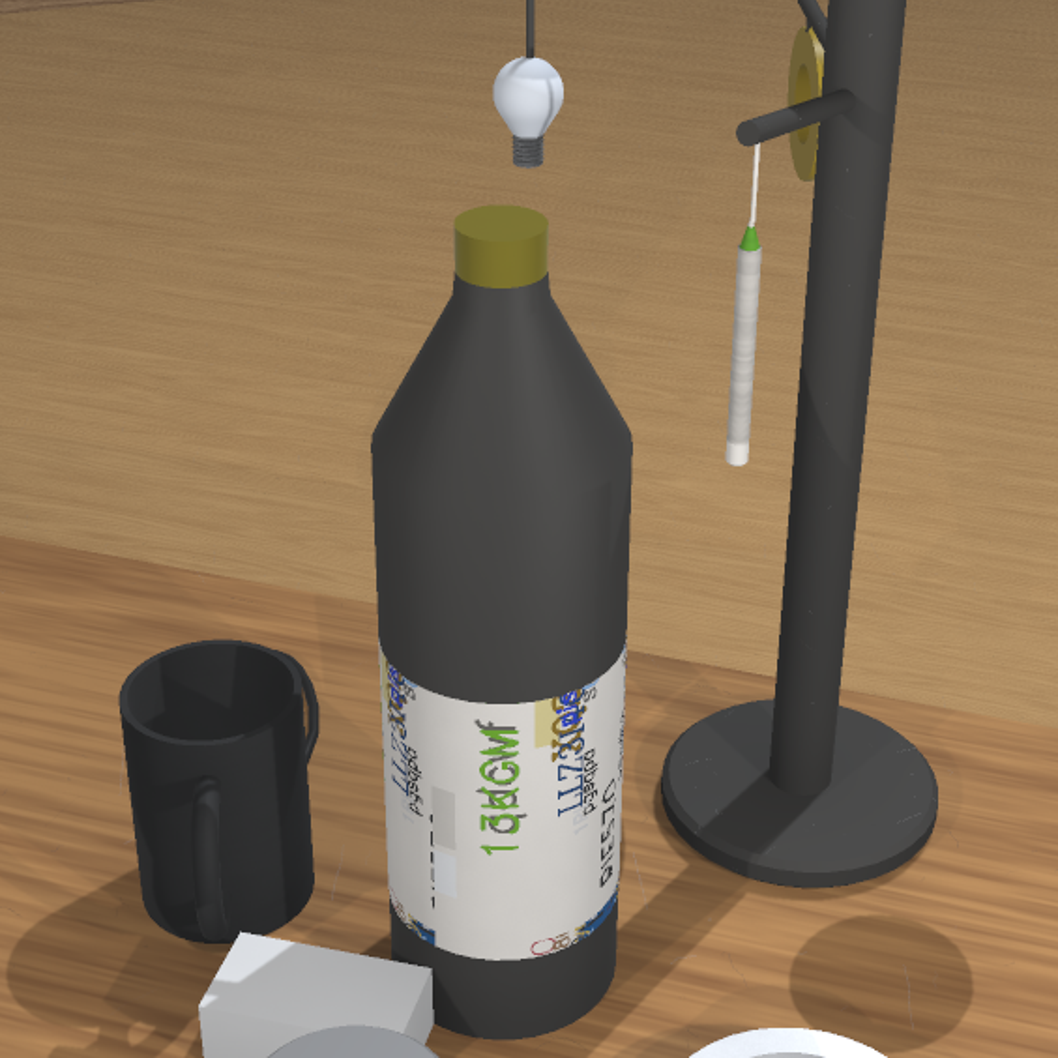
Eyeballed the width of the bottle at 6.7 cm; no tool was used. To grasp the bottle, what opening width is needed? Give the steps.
Distance ≈ 71.0 cm
Opposite edges: (379, 621), (626, 621)
Size in the image = 626 - 379 = 247 px
Focal length ≈ 2070 px
Physical size = distance · size in the image / focal length = 71.0 · 247 / 2070 = 8.5 cm
